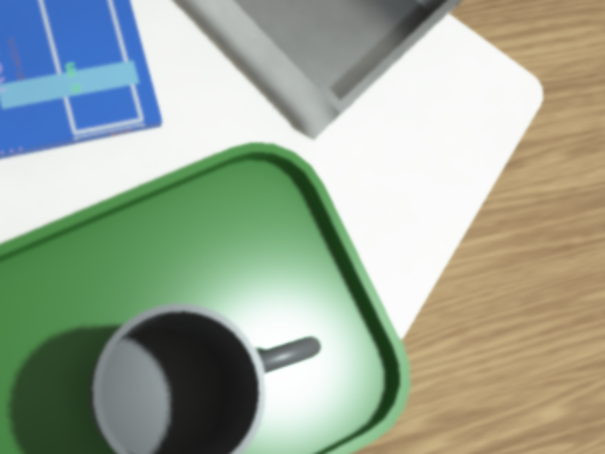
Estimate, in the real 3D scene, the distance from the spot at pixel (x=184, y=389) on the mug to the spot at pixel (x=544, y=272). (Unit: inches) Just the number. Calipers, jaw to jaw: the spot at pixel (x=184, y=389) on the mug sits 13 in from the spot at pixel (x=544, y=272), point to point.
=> 13
